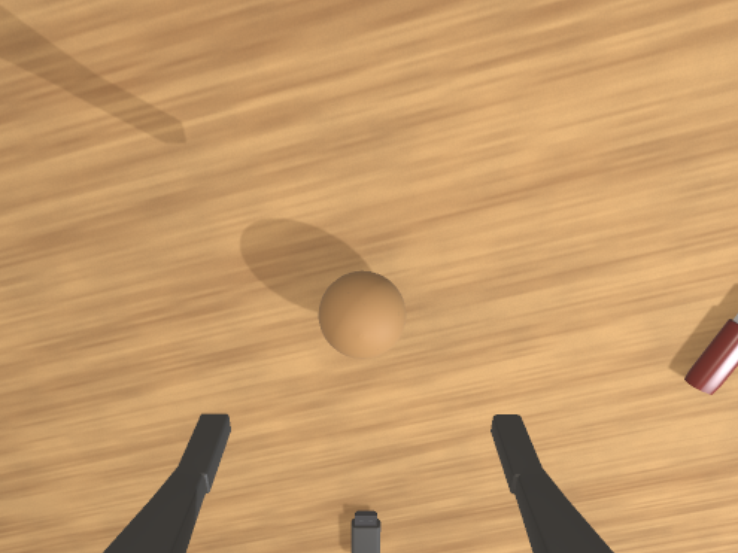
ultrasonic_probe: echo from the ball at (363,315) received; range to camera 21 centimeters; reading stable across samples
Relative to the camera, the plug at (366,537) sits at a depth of 31 centimeters.
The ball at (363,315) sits 21 centimeters from the camera.
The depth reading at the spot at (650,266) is 24 centimeters.
